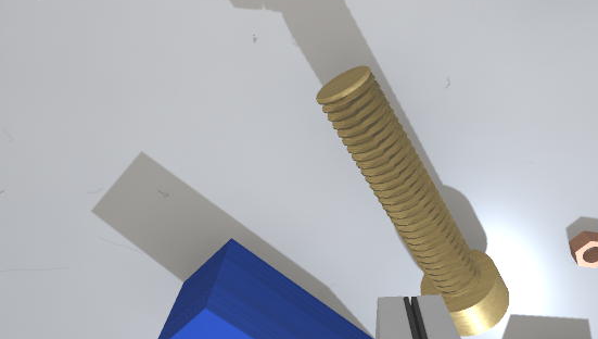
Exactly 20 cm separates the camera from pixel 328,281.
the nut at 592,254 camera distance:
18 cm
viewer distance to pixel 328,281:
20 cm
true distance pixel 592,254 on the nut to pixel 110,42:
20 cm
